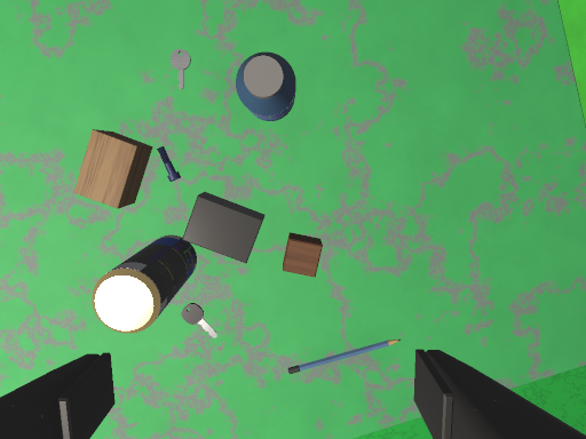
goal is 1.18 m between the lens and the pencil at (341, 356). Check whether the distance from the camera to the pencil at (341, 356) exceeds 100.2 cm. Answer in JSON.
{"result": false}
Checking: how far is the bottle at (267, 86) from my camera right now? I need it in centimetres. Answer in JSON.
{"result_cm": 30.7}
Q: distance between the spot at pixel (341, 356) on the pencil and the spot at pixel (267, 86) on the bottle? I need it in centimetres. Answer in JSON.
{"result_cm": 30.5}
